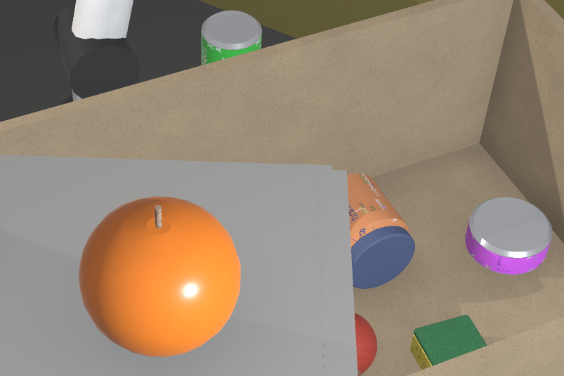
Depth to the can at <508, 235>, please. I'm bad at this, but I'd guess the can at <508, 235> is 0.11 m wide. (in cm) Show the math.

Actual span ≈ 8.4 cm
Edges: (468, 223), (548, 248)
Apparent span = sqrt((548 - 468)^2 + (248 - 223)^2) = 84 px
Focal length ≈ 1260 px
Depth = focal length * actual span / apparent span = 1260 * 8.4 / 84 = 126.0 cm
